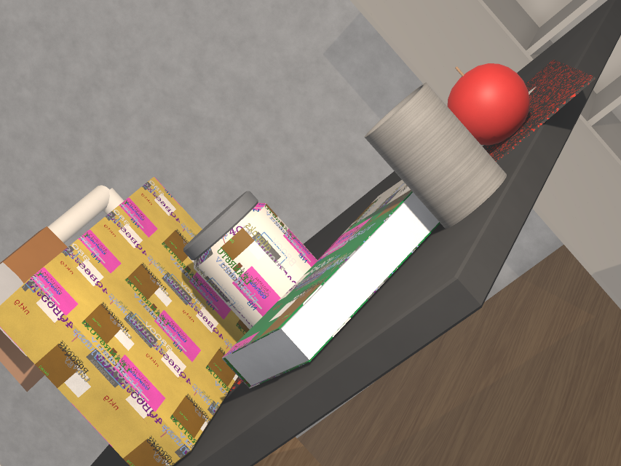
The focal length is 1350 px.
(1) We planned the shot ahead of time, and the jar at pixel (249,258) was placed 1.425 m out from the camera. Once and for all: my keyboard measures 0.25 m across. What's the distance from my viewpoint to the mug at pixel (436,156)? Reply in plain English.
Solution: That's 1.245 m.
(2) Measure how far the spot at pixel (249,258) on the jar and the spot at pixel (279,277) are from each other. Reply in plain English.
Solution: I get 0.038 m.
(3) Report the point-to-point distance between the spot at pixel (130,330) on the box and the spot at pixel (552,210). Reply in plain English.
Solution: I get 2.321 m.
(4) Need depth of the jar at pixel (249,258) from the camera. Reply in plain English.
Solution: The camera is 1.425 m from the jar at pixel (249,258).
